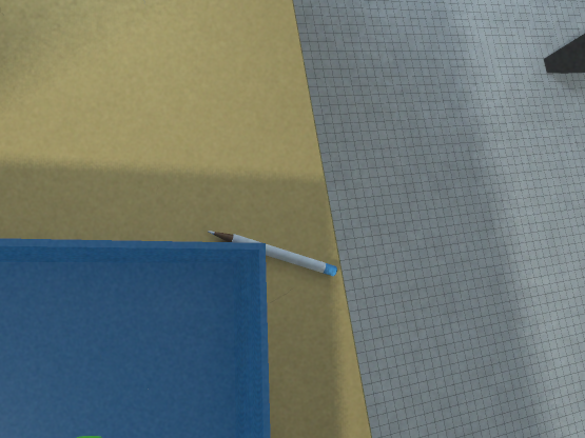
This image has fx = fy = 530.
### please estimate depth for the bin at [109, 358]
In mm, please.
374 millimeters from the camera.

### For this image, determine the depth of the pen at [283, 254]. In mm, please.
It's 426 millimeters away.

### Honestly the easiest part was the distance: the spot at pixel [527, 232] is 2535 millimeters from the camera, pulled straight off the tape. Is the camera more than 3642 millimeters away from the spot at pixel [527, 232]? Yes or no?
No.

